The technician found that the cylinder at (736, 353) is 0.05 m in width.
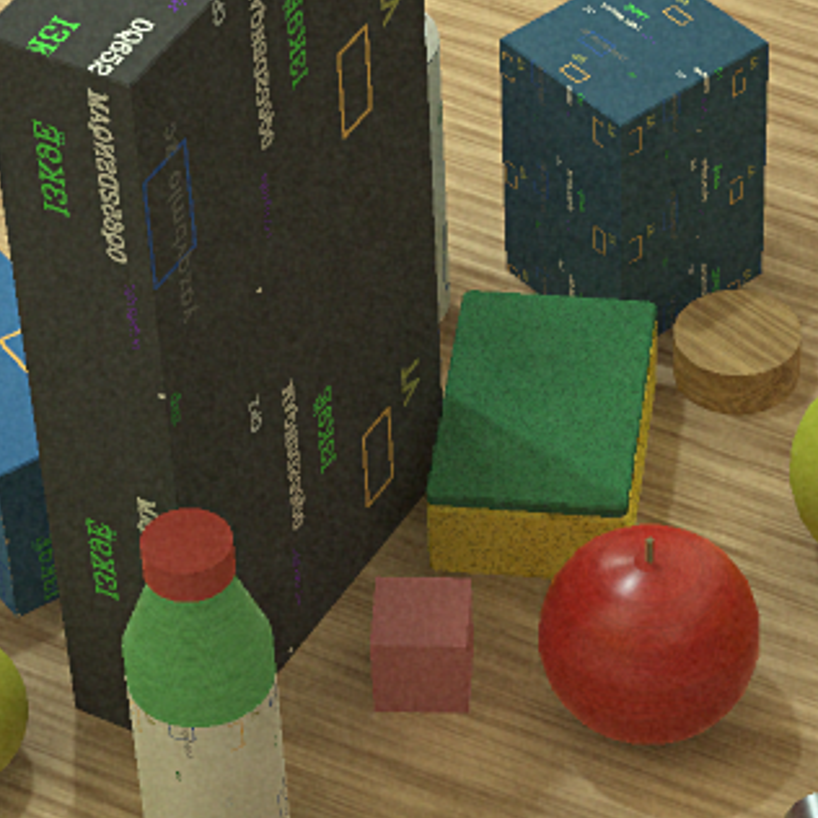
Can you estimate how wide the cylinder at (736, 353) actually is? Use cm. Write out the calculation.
True span: about 5.0 cm (as stated)
There's nothing to calculate: the width is 5.0 cm.
